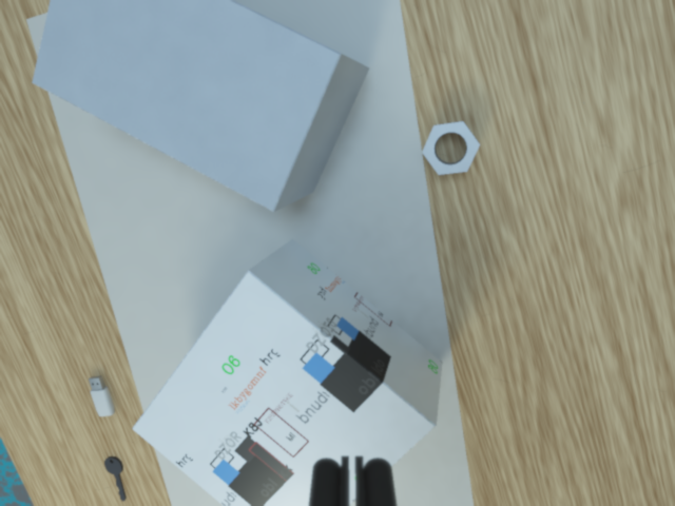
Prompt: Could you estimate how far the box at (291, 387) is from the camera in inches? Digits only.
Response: 12.6

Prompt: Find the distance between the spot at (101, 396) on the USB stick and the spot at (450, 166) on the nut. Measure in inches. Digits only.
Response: 14.8

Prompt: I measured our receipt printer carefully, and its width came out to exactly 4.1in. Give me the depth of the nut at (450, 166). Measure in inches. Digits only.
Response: 12.9

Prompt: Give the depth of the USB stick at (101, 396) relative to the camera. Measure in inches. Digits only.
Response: 18.3

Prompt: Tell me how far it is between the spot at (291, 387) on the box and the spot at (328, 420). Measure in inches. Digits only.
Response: 1.2

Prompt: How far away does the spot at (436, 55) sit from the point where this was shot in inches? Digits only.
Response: 13

